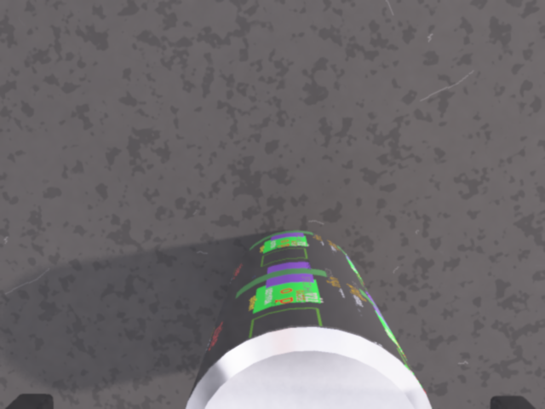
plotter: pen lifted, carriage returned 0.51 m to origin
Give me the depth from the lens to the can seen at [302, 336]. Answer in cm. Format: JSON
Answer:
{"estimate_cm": 10.5}
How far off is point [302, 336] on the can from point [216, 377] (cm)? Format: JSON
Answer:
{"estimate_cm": 2.3}
